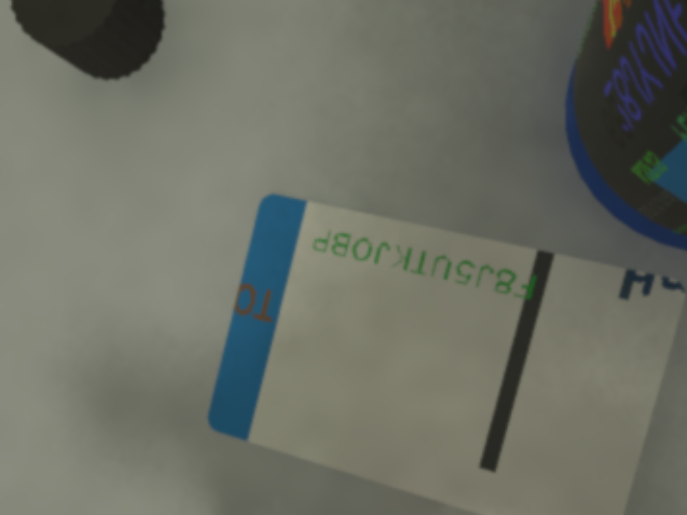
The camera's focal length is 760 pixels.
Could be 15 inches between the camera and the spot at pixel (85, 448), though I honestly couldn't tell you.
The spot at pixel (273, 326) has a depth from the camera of 6.5 inches.
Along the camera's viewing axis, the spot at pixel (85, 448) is 6.7 inches out.
